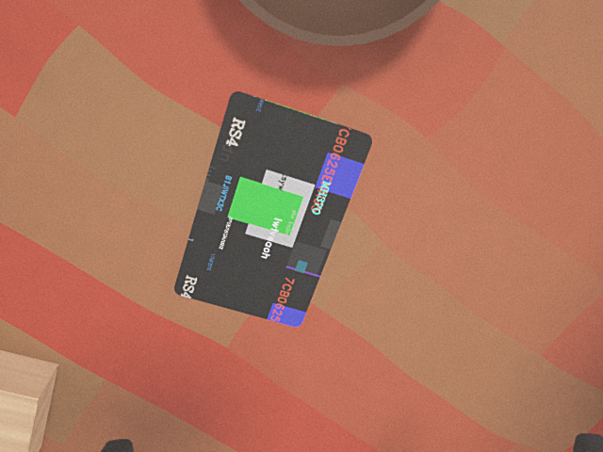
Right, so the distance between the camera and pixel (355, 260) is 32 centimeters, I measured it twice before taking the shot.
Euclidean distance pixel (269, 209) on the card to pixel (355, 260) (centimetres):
5.2
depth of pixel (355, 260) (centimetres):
32
